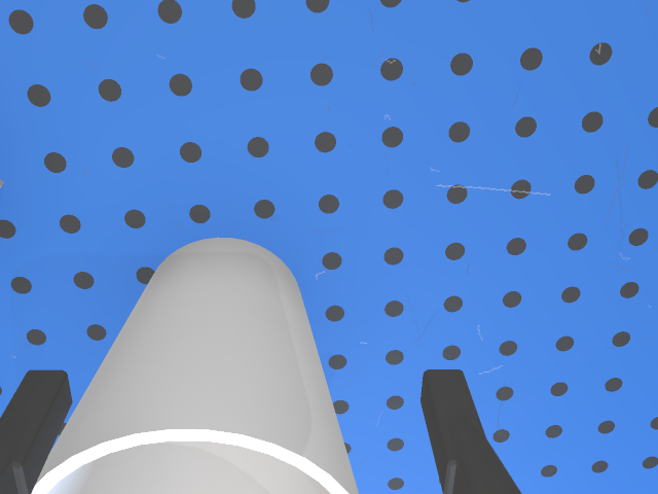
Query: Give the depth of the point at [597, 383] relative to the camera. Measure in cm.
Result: 28.4 centimeters
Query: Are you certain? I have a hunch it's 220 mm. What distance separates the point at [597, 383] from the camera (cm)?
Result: 28.4 centimeters
